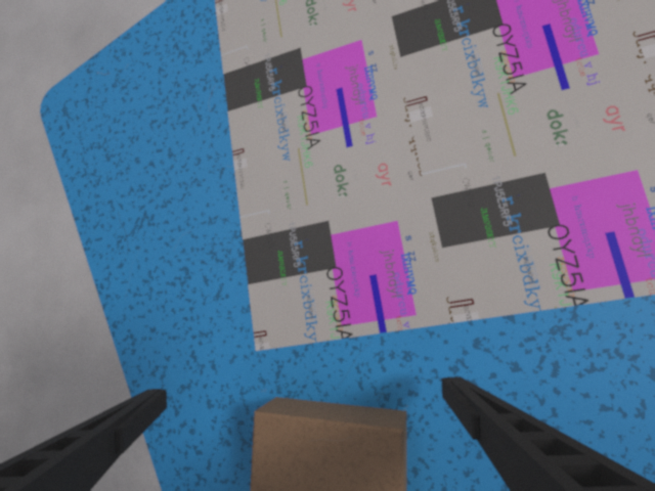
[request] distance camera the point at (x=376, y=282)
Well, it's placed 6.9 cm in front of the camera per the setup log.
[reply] 6.9 cm
